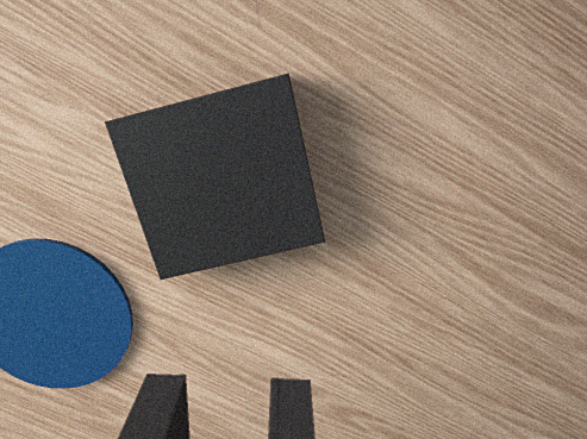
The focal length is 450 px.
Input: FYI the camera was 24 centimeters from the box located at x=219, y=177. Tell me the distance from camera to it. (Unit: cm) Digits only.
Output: 24
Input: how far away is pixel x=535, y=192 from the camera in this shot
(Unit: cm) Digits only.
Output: 27.9
